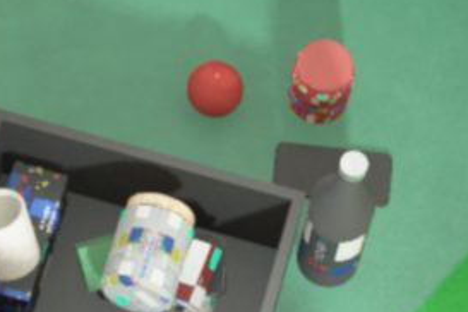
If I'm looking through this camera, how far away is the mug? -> 3.59m
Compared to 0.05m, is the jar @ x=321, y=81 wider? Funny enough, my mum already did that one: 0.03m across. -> No
